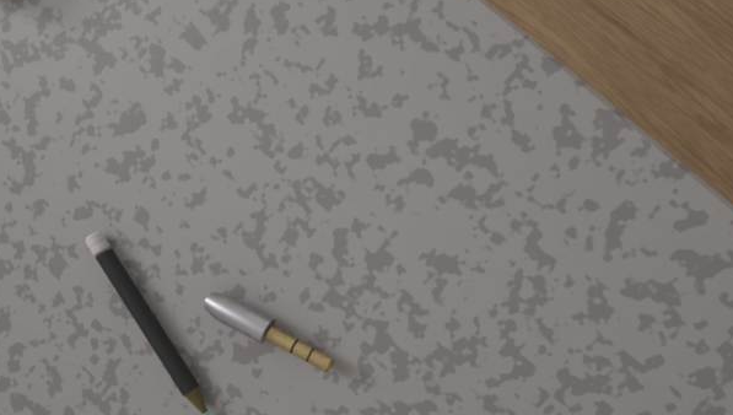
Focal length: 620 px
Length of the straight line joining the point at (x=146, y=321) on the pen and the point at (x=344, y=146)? 11.4 cm
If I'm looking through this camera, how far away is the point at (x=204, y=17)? 26.4 cm
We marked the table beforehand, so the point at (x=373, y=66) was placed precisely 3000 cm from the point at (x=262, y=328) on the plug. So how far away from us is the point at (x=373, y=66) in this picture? 24.8 cm
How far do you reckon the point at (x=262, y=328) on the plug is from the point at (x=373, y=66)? That 3000 cm doesn't fit this picture. I'd estimate 11.4 cm.
